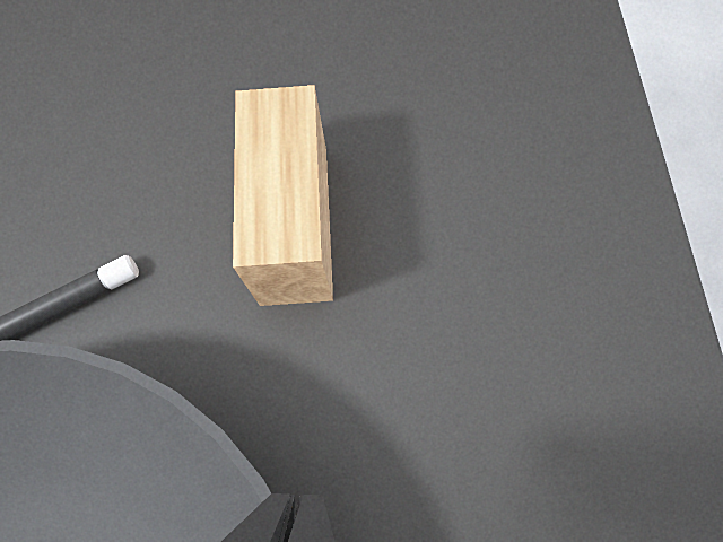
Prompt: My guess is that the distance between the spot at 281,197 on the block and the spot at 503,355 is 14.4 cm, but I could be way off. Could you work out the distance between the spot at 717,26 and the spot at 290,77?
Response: Approx. 105.8 cm.

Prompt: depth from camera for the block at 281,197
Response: Approx. 18.1 cm.

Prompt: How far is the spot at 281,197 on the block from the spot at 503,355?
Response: Approx. 9 cm.

